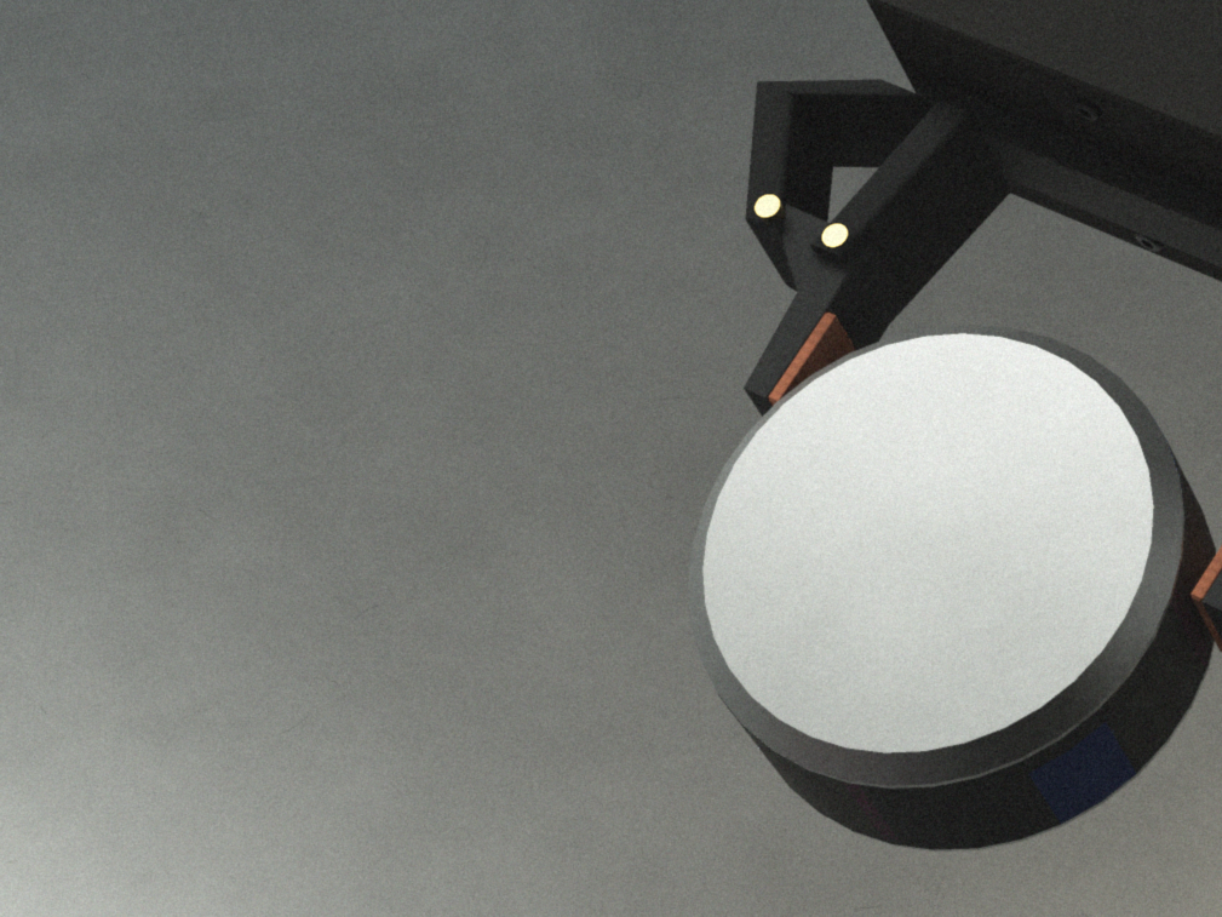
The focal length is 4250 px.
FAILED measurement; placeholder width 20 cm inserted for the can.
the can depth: 69.1 cm
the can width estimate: 8.3 cm
